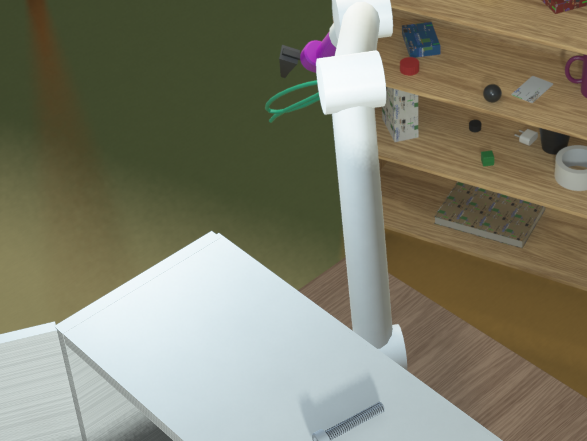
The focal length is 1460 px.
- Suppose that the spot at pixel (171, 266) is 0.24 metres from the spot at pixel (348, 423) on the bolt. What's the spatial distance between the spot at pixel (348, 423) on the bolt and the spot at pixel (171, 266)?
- 0.24 metres
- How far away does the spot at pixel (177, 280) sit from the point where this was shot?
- Approximately 1.22 metres
